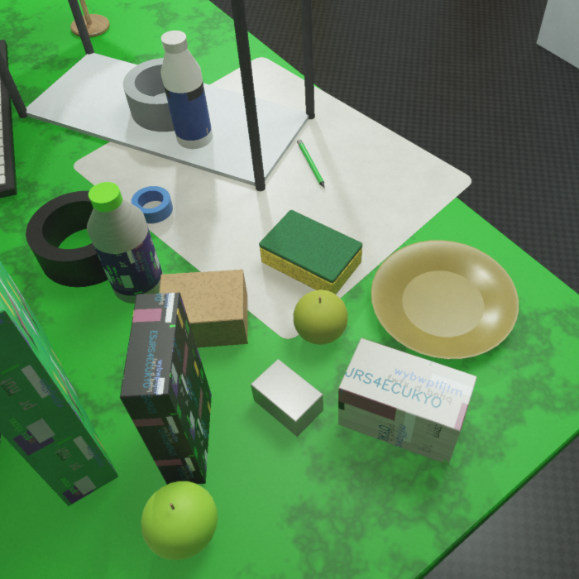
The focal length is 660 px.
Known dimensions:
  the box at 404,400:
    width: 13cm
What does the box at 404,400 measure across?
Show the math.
Physical span ≈ 13.0 cm (your figure)
There's nothing to calculate: the width is 13.0 cm.
